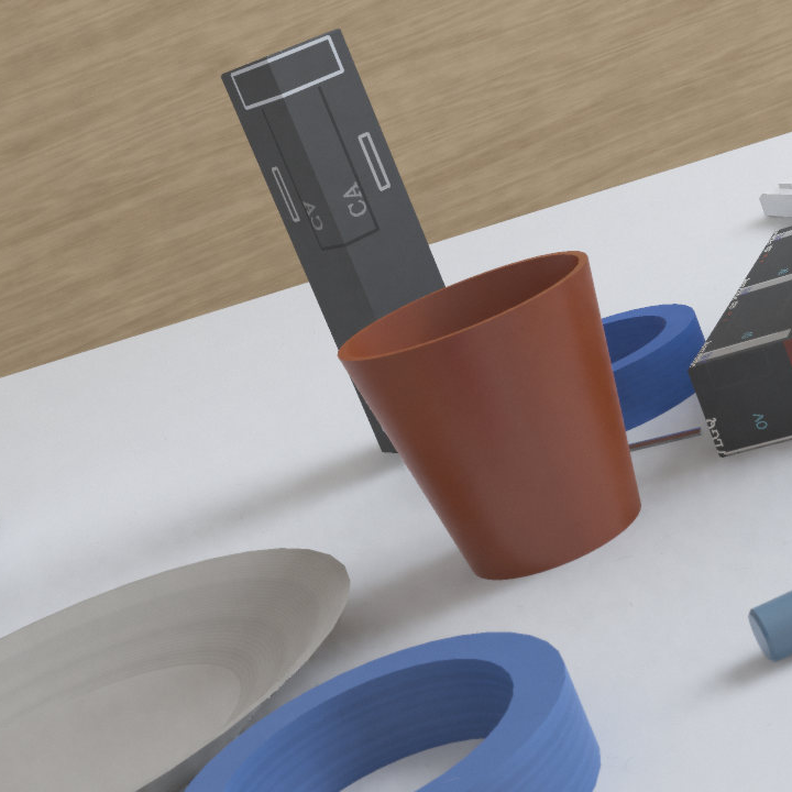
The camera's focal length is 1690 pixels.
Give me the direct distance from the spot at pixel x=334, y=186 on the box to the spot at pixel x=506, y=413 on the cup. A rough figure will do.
A string stretched from the spot at pixel x=334, y=186 on the box to the spot at pixel x=506, y=413 on the cup would measure 22 centimeters.
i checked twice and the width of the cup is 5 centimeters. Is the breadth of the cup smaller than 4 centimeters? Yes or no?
no
